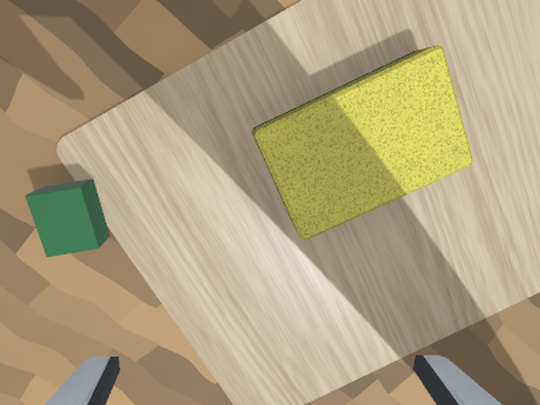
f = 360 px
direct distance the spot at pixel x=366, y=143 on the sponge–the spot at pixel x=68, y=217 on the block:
6.8 inches
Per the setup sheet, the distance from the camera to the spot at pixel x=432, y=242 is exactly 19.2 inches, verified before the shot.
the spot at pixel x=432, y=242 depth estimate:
19.2 inches
